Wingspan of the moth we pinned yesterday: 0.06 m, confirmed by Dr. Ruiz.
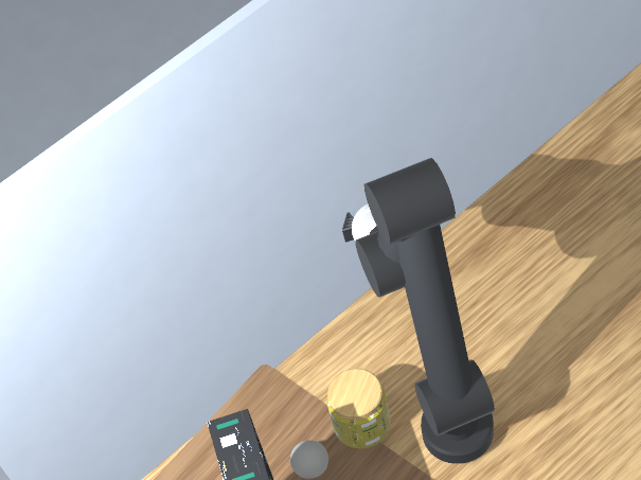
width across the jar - 0.08 m
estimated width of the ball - 0.05 m
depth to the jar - 2.08 m
